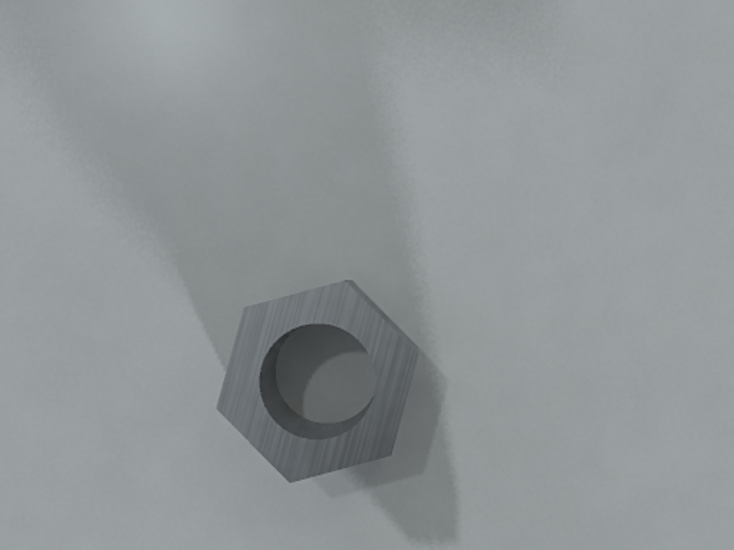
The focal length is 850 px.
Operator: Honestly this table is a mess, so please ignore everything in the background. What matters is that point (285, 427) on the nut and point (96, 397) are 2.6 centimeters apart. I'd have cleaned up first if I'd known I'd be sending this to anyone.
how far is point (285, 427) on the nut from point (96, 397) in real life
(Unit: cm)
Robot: 2.6 centimeters.
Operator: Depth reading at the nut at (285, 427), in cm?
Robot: 9.5 centimeters.
